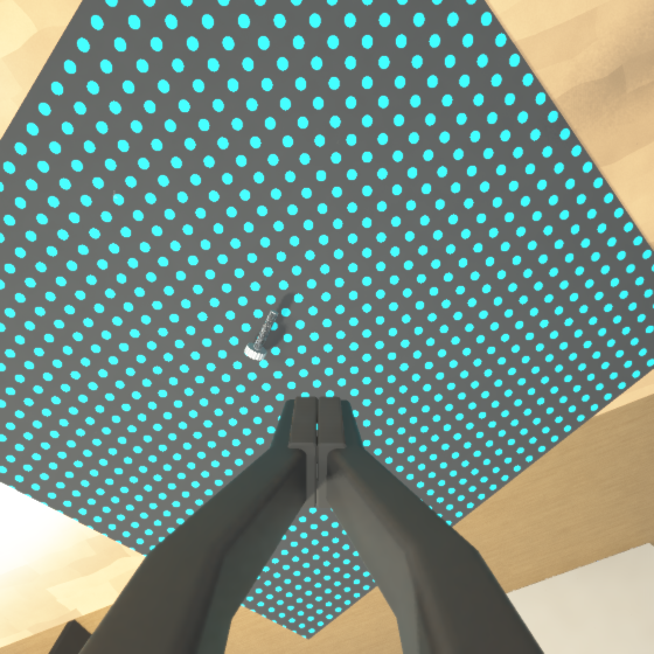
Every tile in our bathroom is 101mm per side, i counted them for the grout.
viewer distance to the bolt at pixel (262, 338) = 207mm
